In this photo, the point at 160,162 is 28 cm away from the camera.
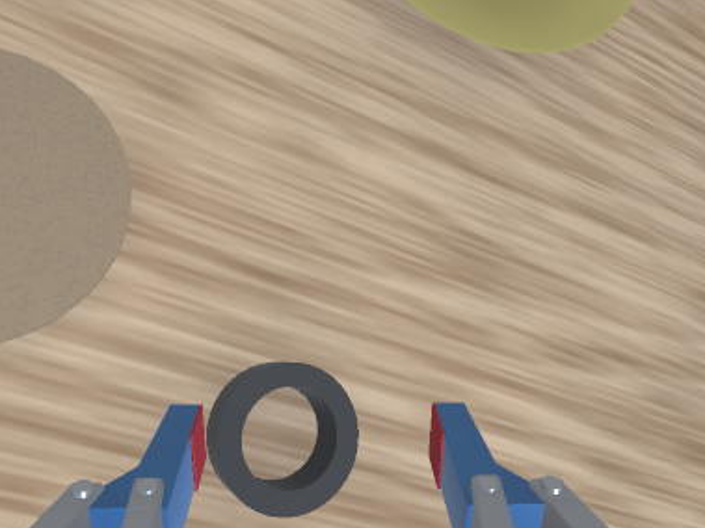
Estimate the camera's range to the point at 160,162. 28 cm
